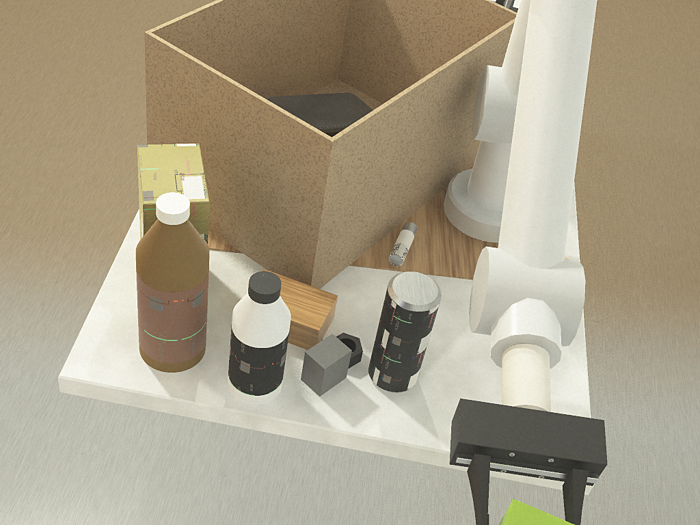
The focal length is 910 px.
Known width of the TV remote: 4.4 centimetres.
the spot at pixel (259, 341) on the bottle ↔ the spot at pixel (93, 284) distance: 150.1 centimetres.
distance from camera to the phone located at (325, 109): 116.9 centimetres.
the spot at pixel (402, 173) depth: 107.1 centimetres.
